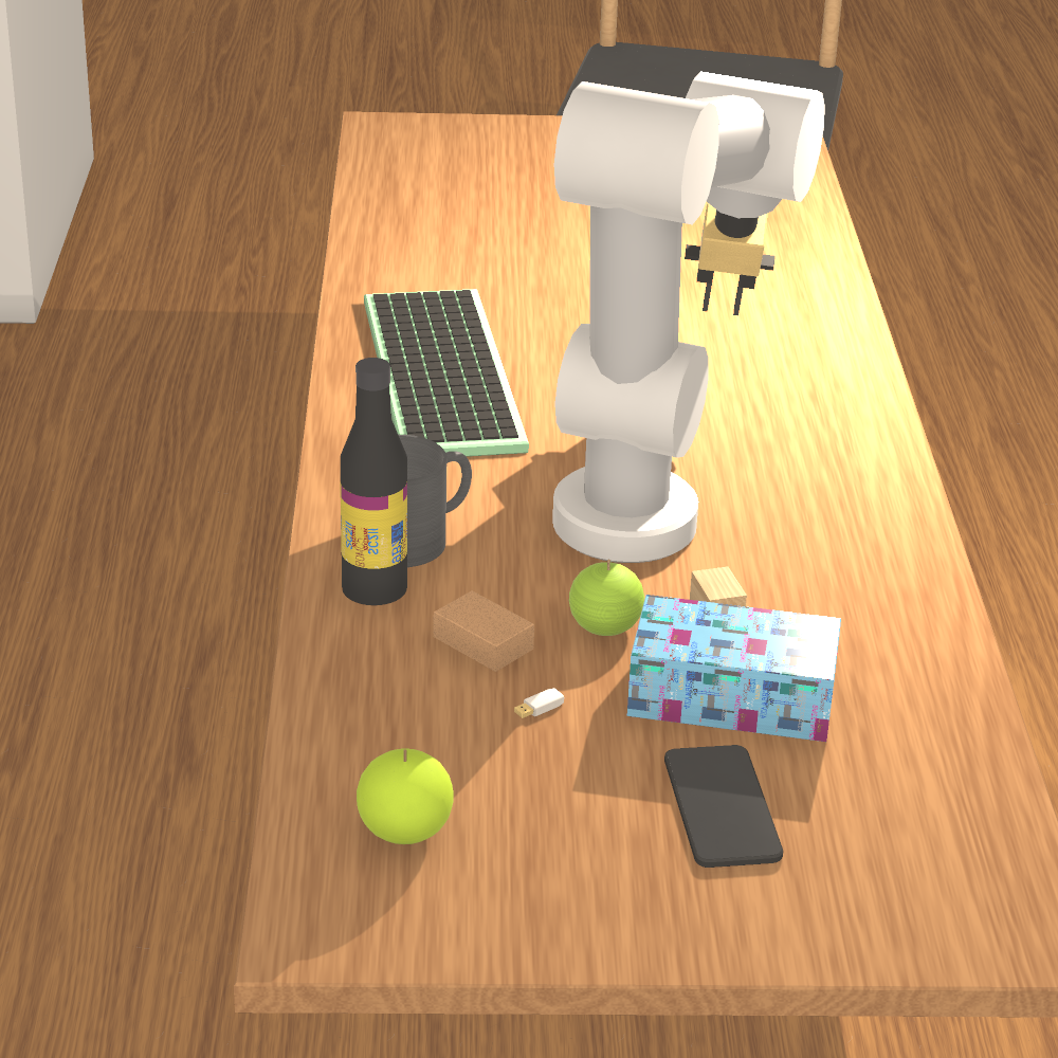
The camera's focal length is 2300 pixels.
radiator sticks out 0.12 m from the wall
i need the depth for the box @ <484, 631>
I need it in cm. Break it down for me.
True size ≈ 8.6 cm
Endpoints: (441, 607), (524, 653)
Apparent size = sqrt((524 - 441)^2 + (653 - 607)^2) = 95 px
Depth = focal length * true size / apparent size = 2300 * 8.6 / 95 = 208.2 cm
